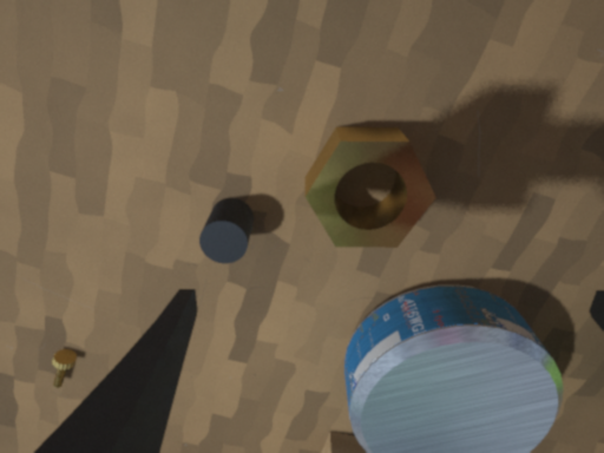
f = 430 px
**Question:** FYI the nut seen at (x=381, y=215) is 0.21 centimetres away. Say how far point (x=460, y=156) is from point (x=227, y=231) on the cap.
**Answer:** About 9 centimetres.

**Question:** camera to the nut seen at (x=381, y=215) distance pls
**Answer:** Roughly 16 centimetres. The 0.21 centimetres figure must have the wrong number or unit.

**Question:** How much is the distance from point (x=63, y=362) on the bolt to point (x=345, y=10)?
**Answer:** About 18.7 centimetres.

